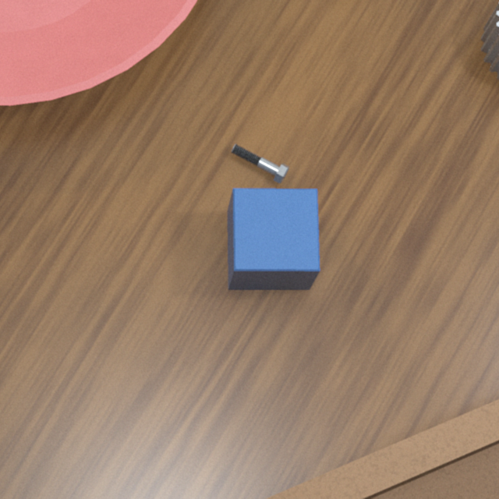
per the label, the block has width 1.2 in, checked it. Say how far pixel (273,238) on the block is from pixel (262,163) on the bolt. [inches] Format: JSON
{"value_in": 1.6}
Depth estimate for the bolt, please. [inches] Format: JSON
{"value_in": 20}
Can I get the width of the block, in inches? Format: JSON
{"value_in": 1.2}
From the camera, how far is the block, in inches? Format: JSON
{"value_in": 18.7}
